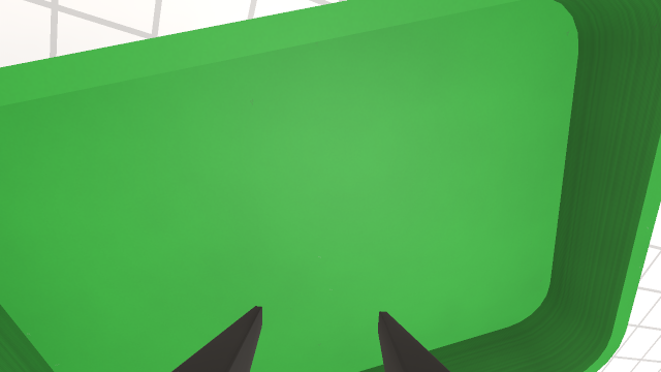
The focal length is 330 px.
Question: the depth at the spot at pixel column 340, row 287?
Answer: About 15.6cm.

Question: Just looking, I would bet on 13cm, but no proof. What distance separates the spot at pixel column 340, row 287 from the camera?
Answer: About 15.6cm.

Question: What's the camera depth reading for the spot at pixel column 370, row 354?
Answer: About 17.8cm.

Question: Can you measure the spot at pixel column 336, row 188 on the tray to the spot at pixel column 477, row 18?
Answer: About 8.2cm.

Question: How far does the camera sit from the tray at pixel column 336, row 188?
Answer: About 13.6cm.

